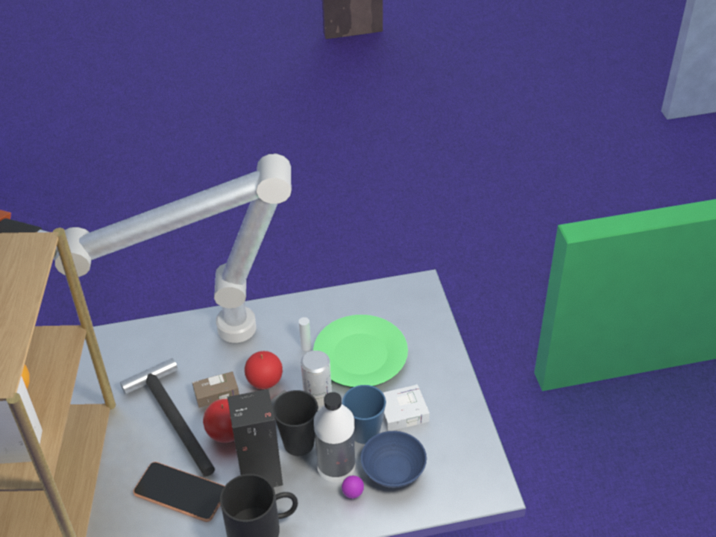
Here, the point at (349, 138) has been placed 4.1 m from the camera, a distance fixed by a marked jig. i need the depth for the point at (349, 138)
4.1 m.
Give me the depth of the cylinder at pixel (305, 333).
The camera is 2.08 m from the cylinder at pixel (305, 333).
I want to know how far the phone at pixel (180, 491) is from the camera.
That's 1.88 m.
